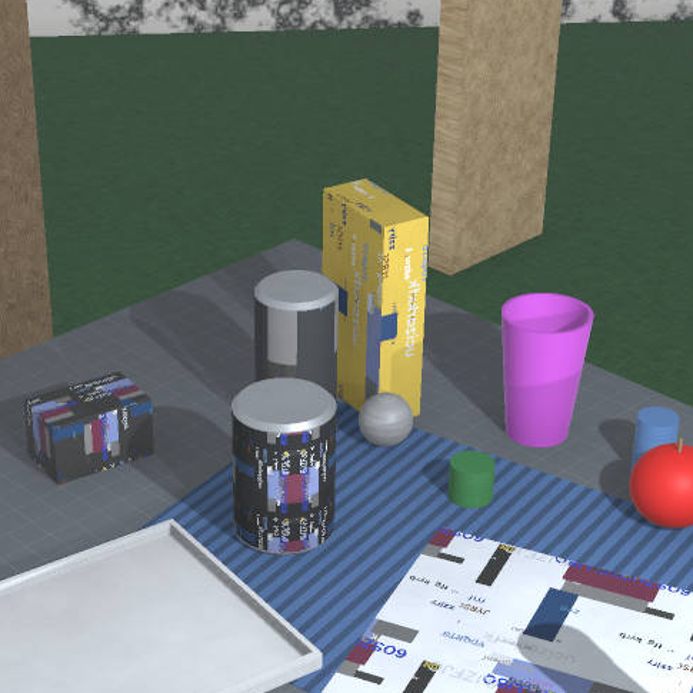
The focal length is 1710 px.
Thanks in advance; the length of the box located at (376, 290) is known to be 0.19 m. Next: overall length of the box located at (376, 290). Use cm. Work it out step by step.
True size: about 19.0 cm (as stated)
No estimate is needed, so the answer is 19.0 cm.
